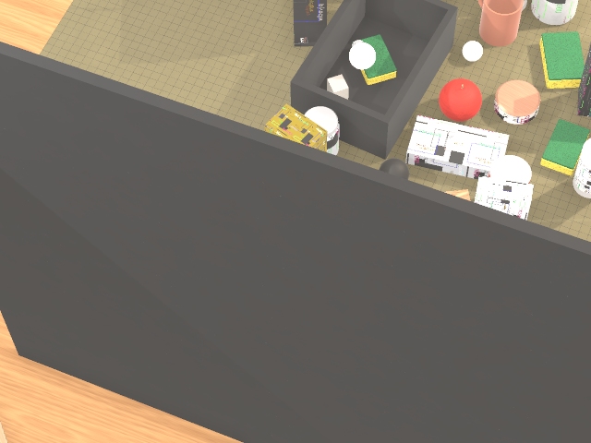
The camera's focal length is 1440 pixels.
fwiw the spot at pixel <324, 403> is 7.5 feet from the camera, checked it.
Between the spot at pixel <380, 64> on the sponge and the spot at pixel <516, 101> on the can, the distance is 0.7 feet.
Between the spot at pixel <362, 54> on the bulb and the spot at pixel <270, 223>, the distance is 1.5 feet.
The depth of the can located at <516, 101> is 7.2 feet.
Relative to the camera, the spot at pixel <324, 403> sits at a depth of 7.5 feet.
